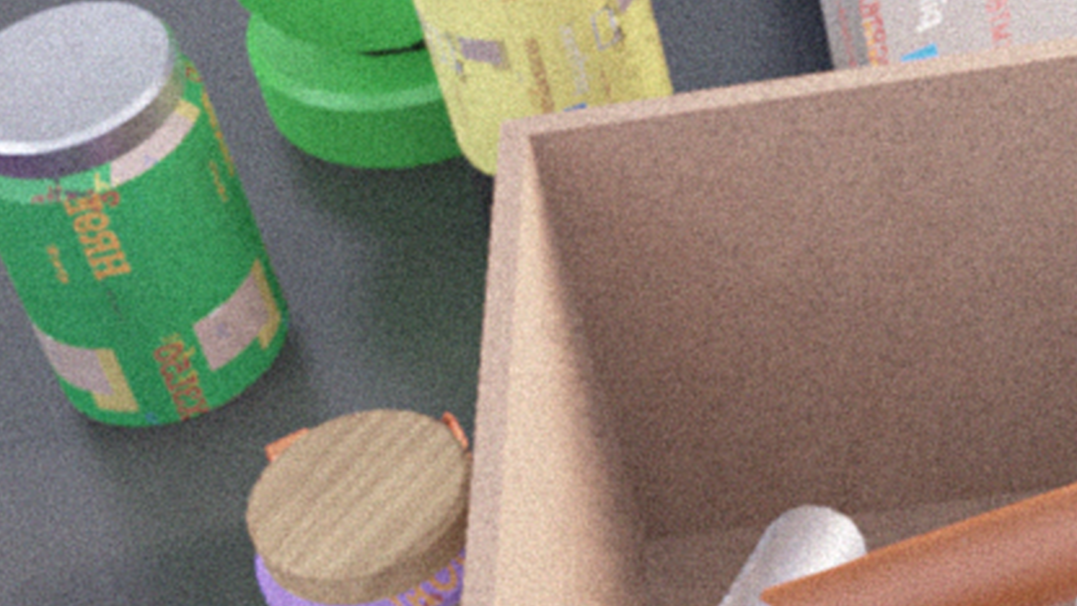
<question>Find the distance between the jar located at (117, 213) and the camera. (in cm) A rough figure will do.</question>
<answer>97 cm</answer>
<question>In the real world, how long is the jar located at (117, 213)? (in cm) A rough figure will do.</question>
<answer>14 cm</answer>
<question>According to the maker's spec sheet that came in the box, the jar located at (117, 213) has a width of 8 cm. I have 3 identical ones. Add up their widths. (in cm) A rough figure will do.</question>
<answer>24 cm</answer>
